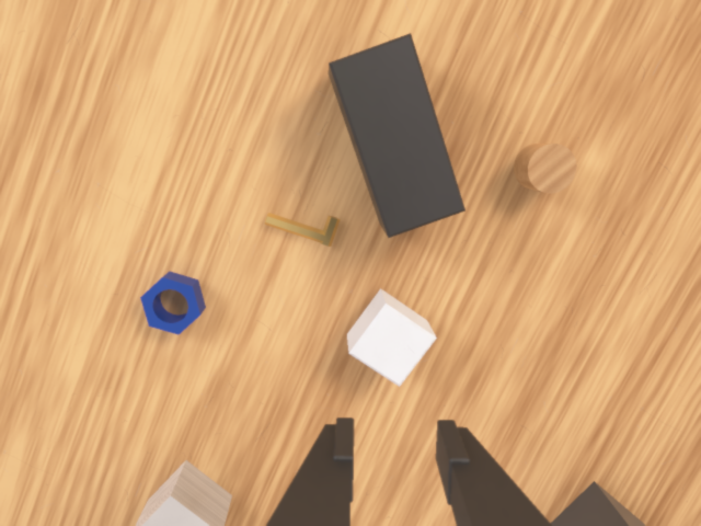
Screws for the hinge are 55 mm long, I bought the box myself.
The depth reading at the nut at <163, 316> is 289 mm.
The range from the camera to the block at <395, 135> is 238 mm.
